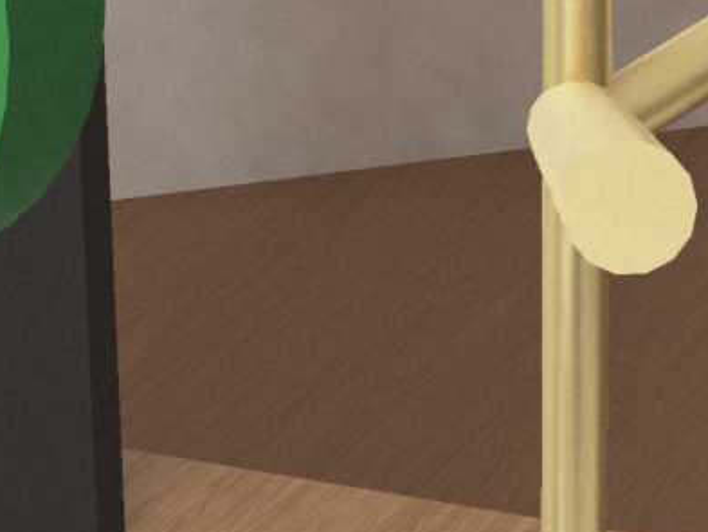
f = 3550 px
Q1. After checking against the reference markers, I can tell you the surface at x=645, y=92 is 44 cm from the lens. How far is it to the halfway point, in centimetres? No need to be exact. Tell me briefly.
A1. That comes to 22 cm.

